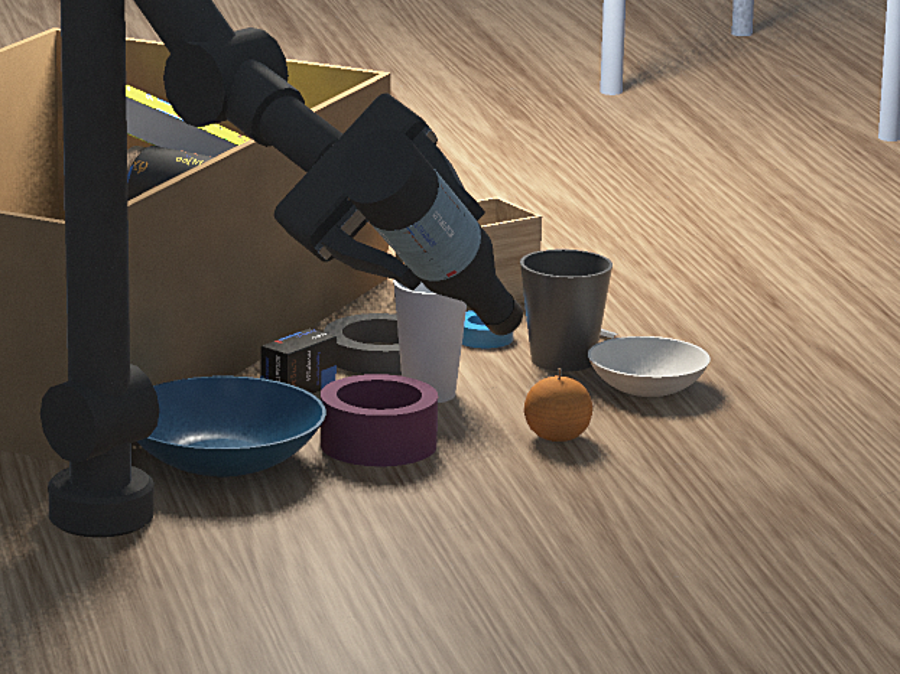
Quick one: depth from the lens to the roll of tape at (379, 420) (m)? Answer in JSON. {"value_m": 2.71}
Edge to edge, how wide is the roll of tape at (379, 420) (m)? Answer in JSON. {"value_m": 0.1}
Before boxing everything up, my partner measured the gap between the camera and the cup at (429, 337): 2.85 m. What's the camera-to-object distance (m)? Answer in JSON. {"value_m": 2.85}
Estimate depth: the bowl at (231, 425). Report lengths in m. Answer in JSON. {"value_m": 2.79}
